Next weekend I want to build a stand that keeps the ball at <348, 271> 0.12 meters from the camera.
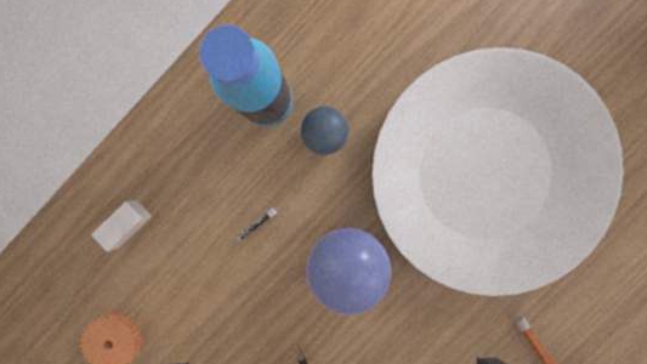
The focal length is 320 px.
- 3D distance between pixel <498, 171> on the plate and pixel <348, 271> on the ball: 0.16 meters
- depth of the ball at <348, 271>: 0.22 meters
